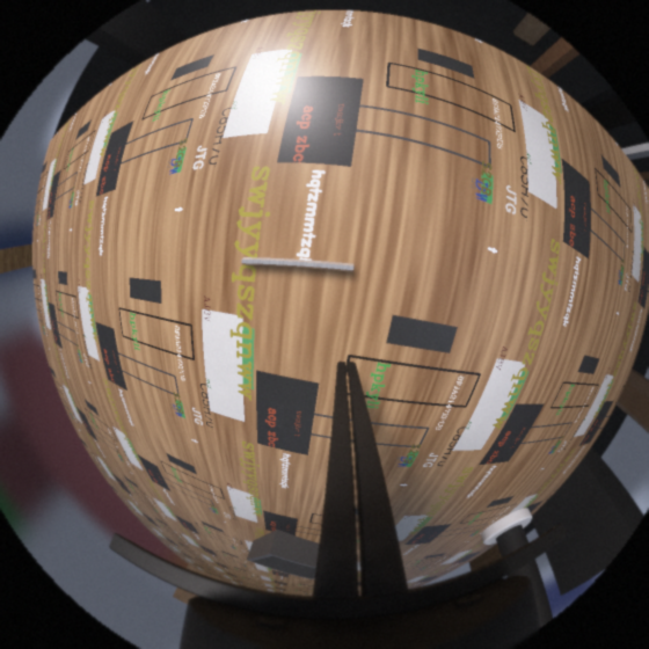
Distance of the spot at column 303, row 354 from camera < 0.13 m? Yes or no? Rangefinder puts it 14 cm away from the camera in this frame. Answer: No
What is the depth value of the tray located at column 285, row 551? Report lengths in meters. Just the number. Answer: 0.196
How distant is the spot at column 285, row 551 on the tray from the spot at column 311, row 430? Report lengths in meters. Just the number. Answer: 0.226
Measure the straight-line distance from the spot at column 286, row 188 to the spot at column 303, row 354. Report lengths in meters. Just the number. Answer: 0.098
